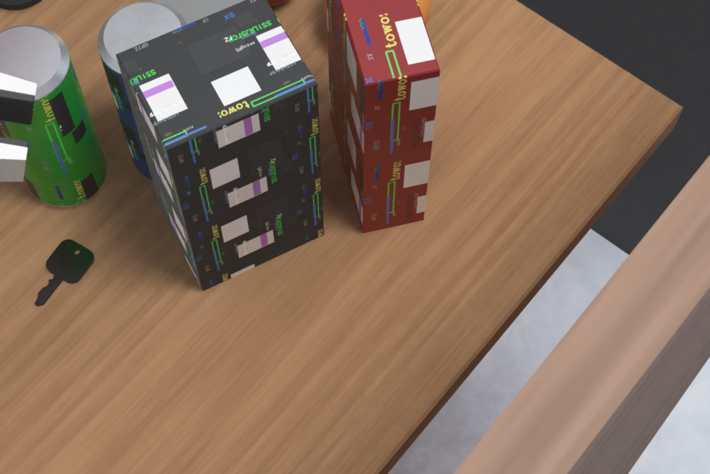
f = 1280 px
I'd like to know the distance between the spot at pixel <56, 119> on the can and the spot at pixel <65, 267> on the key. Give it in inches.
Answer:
4.4
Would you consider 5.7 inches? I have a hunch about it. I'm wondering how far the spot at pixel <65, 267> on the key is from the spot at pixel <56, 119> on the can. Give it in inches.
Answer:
4.4
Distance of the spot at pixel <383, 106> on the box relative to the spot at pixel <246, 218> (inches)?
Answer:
4.6
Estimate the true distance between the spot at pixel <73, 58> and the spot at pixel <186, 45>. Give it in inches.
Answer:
9.3
